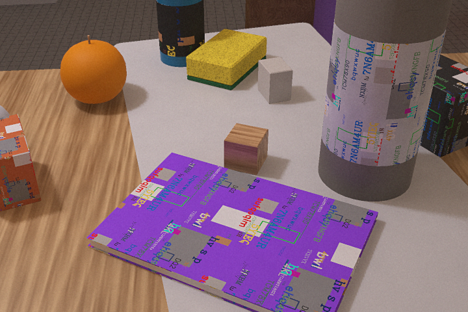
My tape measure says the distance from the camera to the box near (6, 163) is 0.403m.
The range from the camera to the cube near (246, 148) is 0.436m.
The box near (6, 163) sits 0.403m from the camera.
